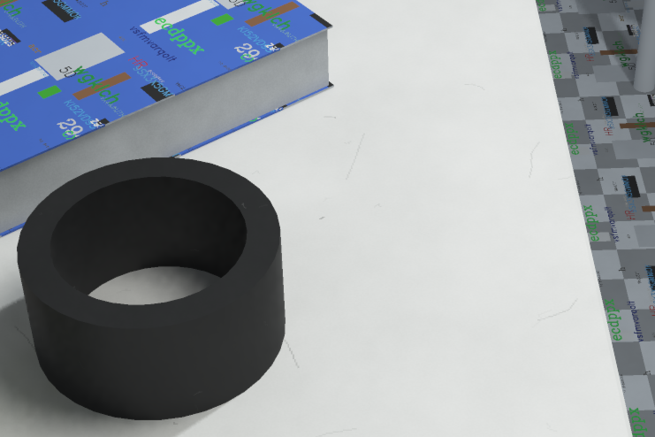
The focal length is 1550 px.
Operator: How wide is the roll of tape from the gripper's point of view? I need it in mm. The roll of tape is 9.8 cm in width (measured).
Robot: 98
